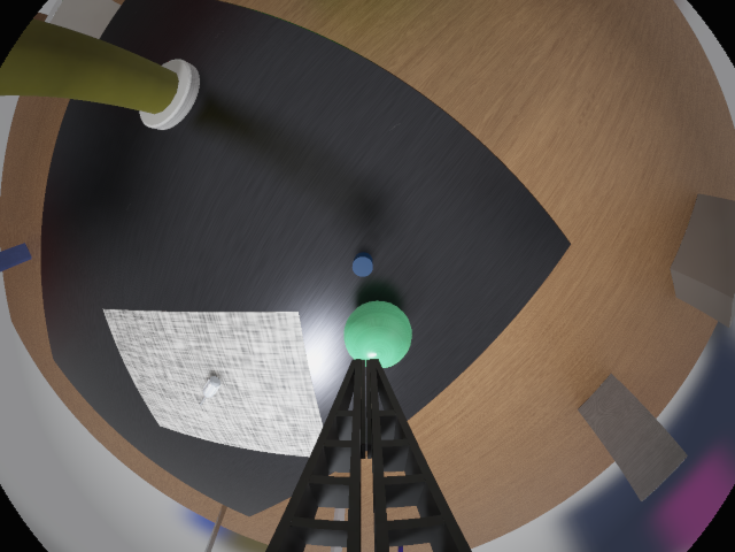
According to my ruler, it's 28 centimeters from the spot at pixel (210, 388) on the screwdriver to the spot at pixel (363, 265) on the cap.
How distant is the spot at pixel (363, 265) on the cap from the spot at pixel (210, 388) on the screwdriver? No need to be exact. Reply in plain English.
I get 28 centimeters.
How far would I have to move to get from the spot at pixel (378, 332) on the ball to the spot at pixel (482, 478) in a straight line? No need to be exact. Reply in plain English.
I get 217 centimeters.
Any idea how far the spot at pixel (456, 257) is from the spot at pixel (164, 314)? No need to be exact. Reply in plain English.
38 centimeters
